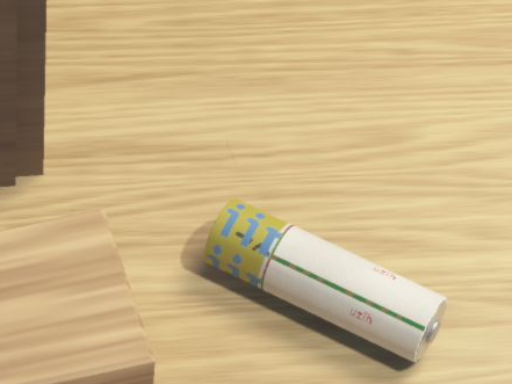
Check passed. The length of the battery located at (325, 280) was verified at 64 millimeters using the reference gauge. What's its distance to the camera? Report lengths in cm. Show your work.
Actual size = 6.4 cm (given)
Endpoints: (214, 226), (437, 333)
Size in the image = √((437 − 214)² + (333 − 226)²) = 247 px
Focal length ≈ 2970 px
Distance = focal length × actual size ÷ size in the image = 2970 × 6.4 ÷ 247 = 77.0 cm
